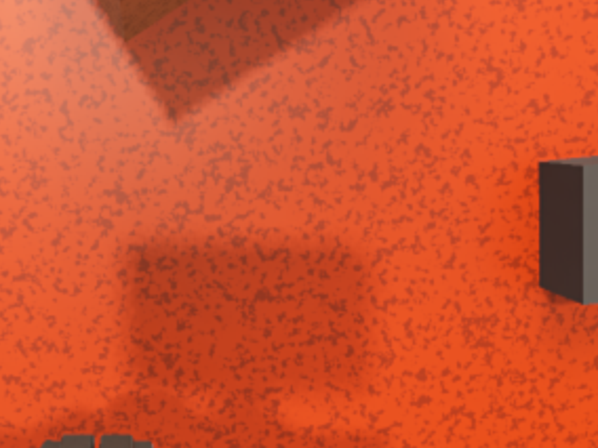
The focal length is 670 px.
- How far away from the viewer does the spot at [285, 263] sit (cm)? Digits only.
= 19.6
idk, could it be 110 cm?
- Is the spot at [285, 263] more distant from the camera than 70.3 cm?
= no
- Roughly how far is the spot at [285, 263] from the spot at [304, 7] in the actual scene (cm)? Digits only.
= 7.1
